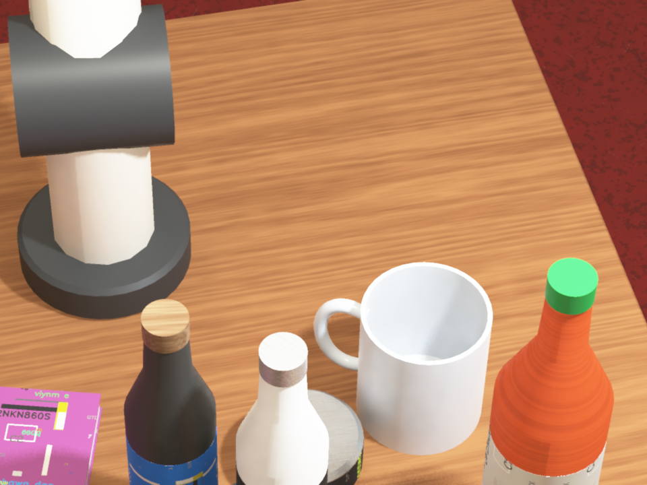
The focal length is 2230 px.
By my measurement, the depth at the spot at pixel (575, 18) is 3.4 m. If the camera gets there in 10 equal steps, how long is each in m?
0.34

